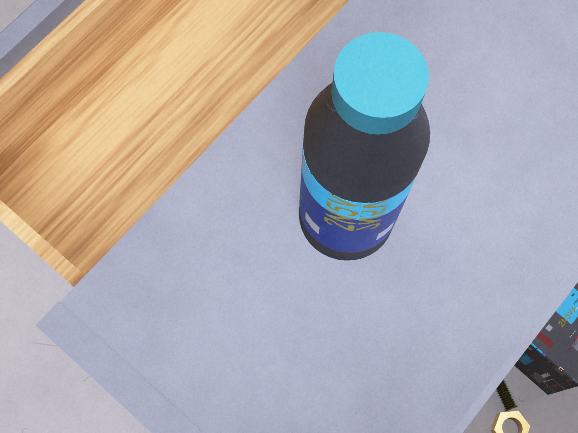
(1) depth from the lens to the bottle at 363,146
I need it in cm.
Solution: 27.1
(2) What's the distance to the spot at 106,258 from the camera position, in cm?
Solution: 38.5
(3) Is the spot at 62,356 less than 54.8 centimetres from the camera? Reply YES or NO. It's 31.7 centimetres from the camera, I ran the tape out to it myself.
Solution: YES
